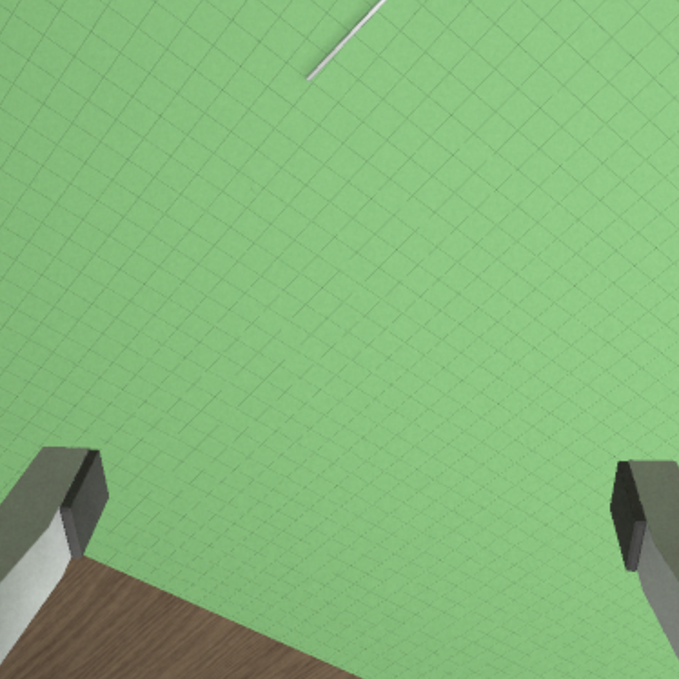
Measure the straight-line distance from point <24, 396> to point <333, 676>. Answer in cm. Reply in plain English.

roughly 170.2 cm

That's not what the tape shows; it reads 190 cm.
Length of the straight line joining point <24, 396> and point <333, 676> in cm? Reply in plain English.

Straight line: 190 cm.

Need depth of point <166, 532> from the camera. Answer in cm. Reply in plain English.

It's 70.5 cm away.

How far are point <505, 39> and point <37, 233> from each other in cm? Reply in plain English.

Straight line: 29.4 cm.

